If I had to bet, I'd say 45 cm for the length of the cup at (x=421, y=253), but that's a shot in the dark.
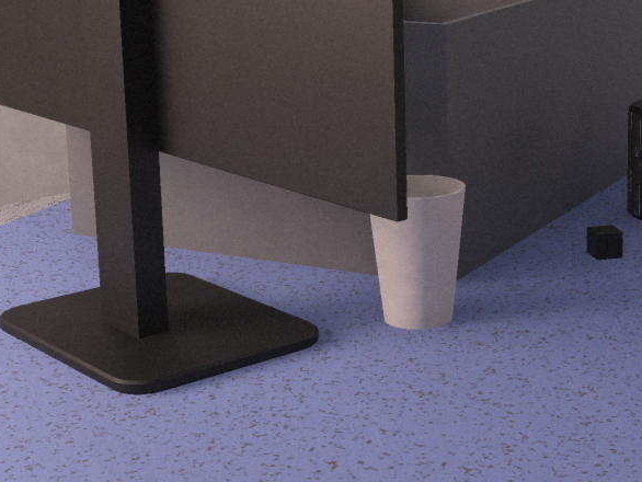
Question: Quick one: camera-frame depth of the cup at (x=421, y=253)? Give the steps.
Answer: True size ≈ 12.3 cm
Opposite edges: (405, 328), (420, 175)
Apparent size = sqrt((420 - 405)^2 + (328 - 175)^2) = 154 px
Focal length ≈ 1510 px
Distance = focal length * true size / apparent size = 1510 * 12.3 / 154 = 120.6 cm
